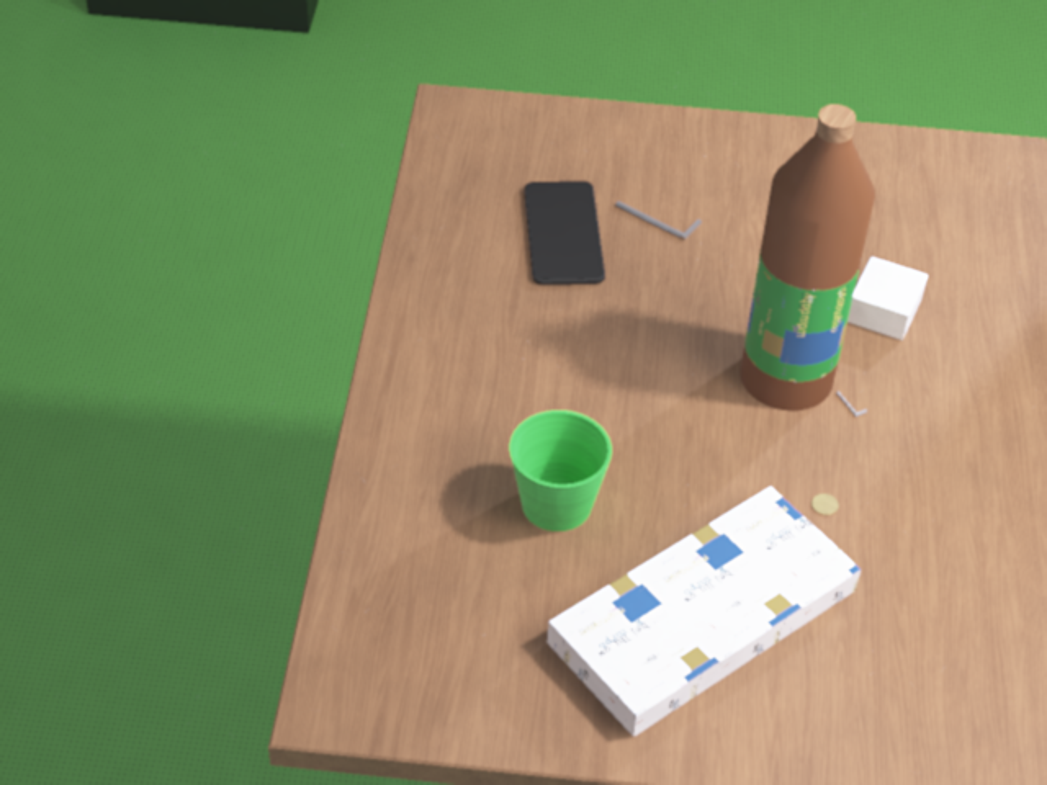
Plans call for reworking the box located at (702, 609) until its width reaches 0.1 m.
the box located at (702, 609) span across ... 0.12 m
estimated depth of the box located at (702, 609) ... 1.53 m
